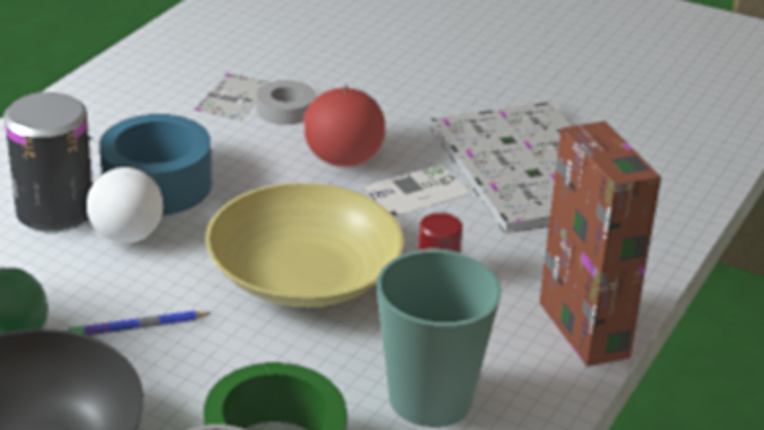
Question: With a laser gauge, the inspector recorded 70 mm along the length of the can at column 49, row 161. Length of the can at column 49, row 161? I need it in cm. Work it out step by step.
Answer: True span ≈ 7.0 cm, as given
Answer: 7.0 cm
